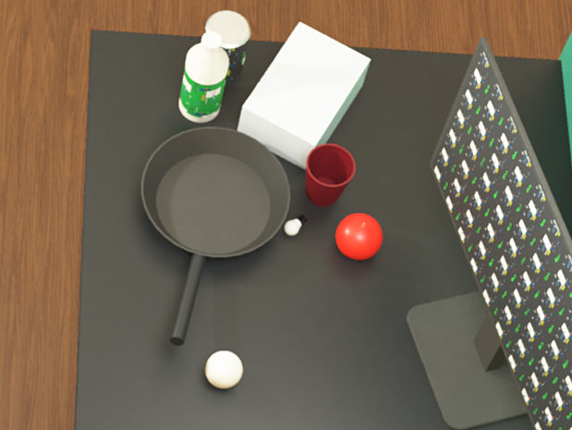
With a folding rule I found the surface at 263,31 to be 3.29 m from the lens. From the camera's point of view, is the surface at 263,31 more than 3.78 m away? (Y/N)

N

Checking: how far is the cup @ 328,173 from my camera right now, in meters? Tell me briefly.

That's 2.47 m.

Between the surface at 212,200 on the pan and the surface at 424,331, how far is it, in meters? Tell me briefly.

0.32 m

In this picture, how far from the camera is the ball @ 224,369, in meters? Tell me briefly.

It's 2.29 m away.

